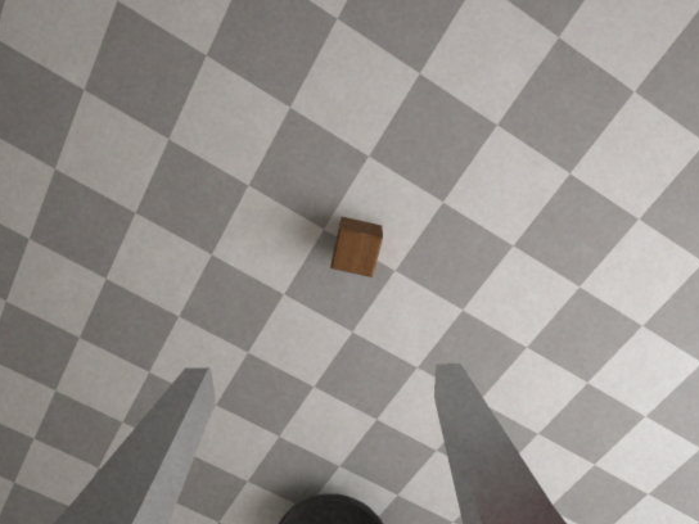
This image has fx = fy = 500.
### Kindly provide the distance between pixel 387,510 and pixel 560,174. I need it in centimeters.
about 31.2 cm

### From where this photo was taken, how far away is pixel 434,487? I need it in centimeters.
about 42 cm

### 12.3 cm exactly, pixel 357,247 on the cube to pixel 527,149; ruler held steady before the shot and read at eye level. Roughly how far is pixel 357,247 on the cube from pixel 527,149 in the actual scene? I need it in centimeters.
12.3 cm

